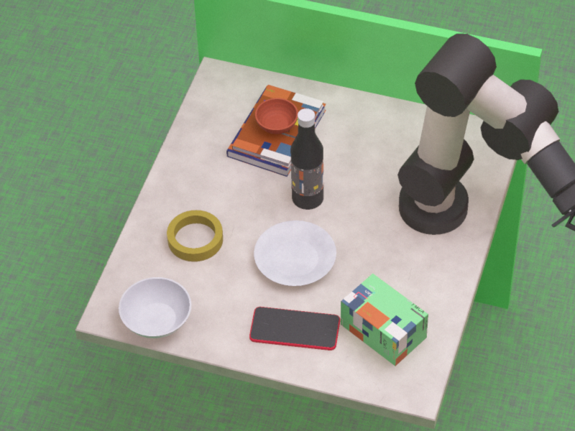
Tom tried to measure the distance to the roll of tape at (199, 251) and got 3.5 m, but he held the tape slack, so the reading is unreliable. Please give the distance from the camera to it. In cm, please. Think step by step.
Actual size ≈ 10.0 cm
Opposite edges: (168, 238), (222, 232)
Size in the image = sqrt((222 - 168)^2 + (238 - 232)^2) = 54 px
Focal length ≈ 1800 px
Depth = focal length * actual size / size in the image = 1800 * 10.0 / 54 = 333.3 cm
